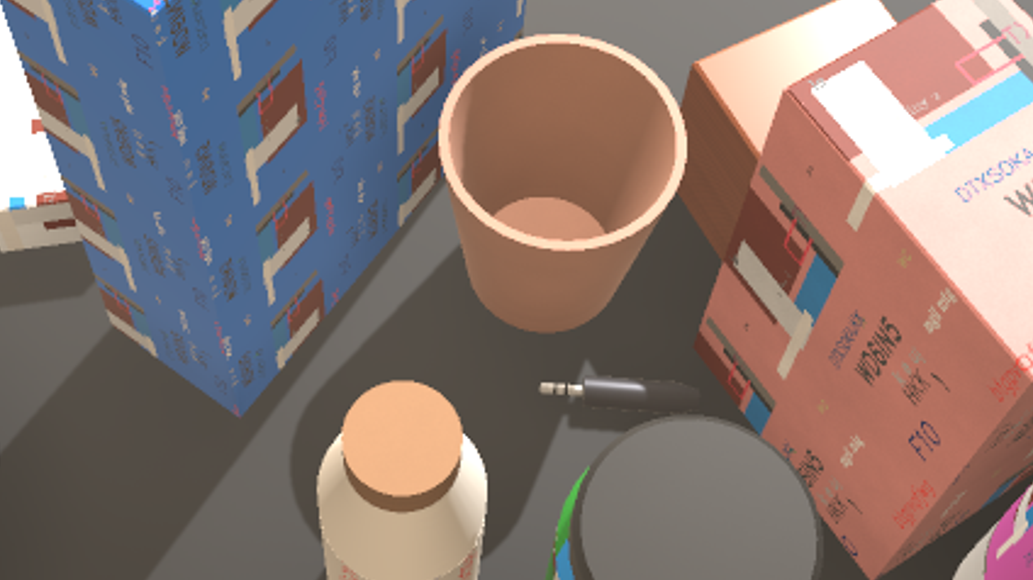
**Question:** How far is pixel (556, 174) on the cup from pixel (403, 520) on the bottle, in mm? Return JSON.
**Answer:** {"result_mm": 181}

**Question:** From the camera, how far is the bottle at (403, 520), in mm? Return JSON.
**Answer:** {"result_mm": 458}

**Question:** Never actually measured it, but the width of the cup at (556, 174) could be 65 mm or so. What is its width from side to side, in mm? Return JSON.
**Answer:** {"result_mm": 71}

